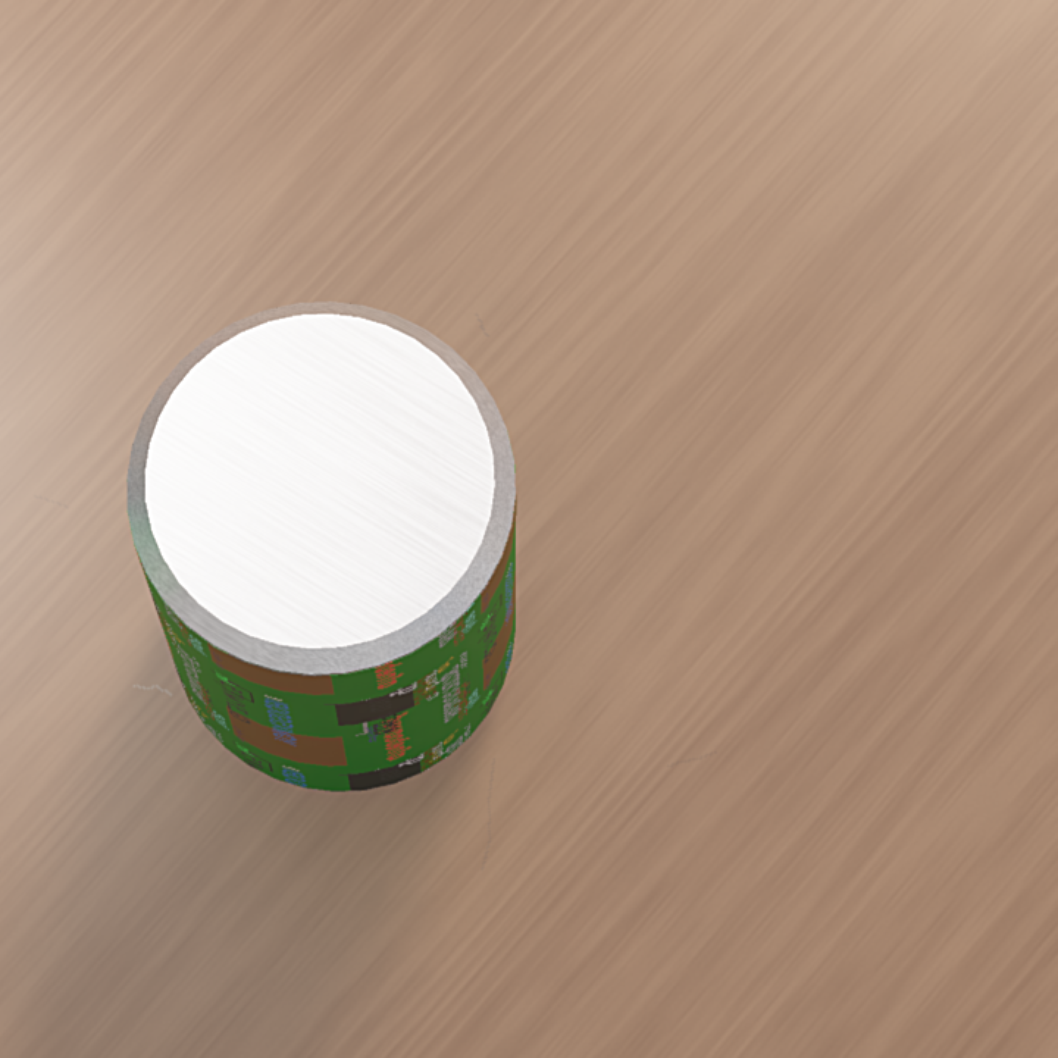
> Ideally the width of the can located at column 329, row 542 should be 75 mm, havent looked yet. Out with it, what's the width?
72 mm
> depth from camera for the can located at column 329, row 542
729 mm
